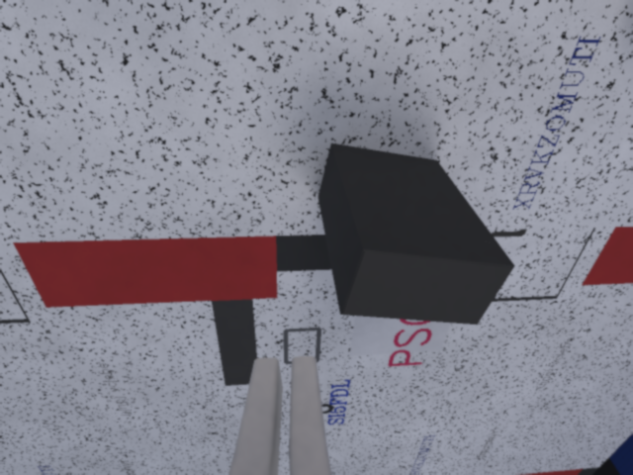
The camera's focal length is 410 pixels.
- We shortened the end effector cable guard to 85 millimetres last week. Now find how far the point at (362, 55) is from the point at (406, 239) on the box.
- about 98 millimetres
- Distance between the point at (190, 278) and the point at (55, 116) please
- about 121 millimetres
